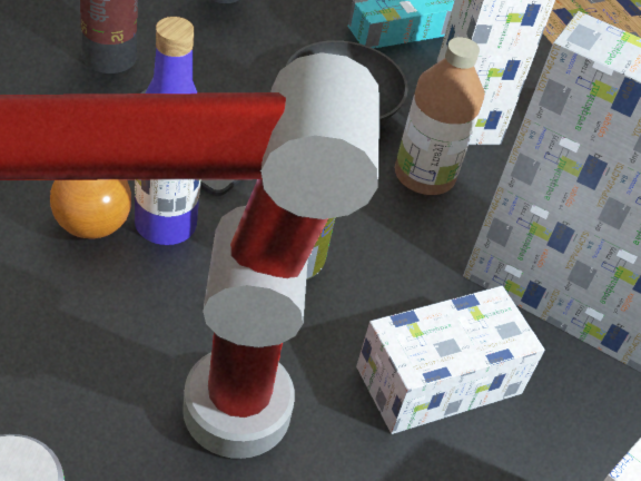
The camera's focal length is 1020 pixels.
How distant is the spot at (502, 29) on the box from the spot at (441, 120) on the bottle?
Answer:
0.112 metres
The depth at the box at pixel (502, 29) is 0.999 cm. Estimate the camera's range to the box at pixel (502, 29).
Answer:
It looks closer to 0.999 metres, so I'd double-check that 0.999 cm.
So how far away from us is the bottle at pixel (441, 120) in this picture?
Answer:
0.98 metres
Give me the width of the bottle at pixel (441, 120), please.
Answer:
0.064 metres
